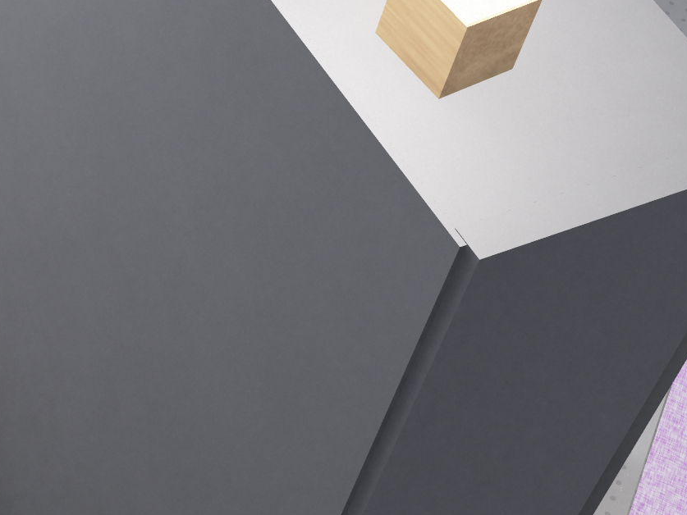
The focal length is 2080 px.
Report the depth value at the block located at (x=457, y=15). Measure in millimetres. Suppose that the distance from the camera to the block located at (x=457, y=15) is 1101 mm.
1101 mm.
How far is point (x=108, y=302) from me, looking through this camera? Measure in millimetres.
1444 mm.
